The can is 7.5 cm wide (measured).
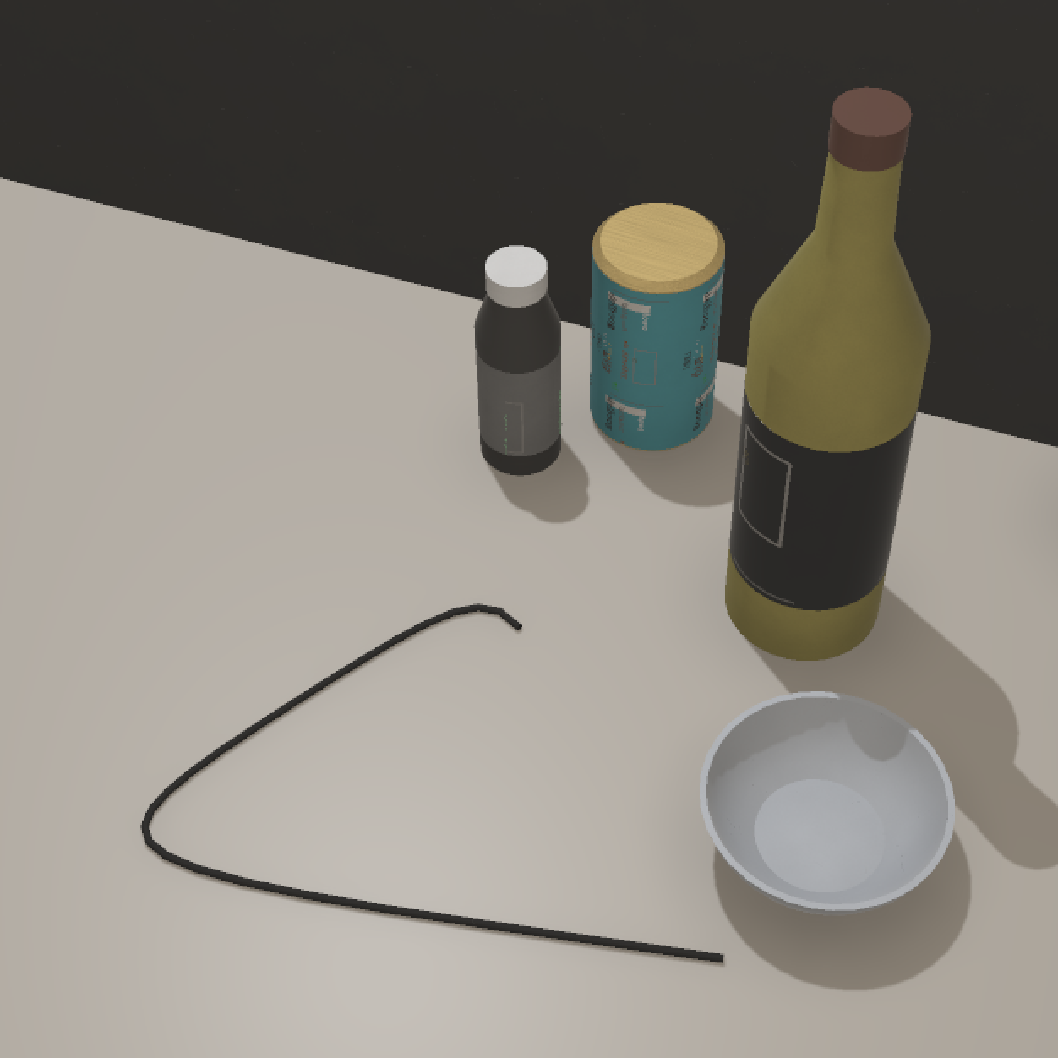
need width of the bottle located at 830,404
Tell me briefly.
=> 8.7 cm
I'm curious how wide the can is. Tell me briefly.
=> According to the information above, 7.5 cm.
